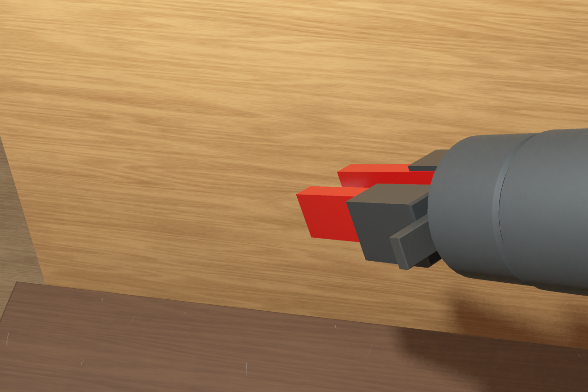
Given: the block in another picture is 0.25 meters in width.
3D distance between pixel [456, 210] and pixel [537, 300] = 0.41 meters
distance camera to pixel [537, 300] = 0.76 meters
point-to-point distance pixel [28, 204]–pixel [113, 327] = 0.13 meters
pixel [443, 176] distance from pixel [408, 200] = 0.02 meters
